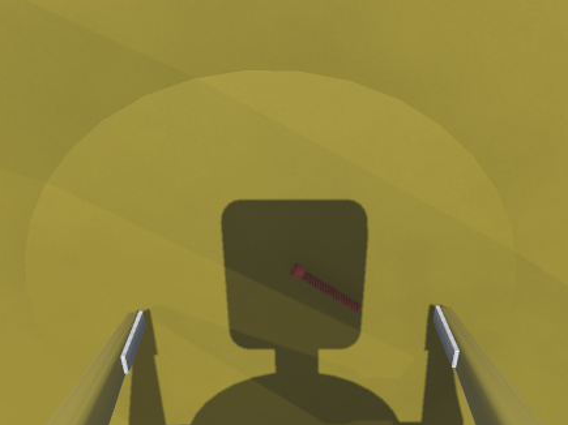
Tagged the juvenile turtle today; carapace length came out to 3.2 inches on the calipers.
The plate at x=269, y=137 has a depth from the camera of 4.8 inches.
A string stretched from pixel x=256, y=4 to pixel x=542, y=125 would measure 3 inches.
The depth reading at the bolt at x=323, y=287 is 5.6 inches.
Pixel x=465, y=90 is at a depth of 4.4 inches.
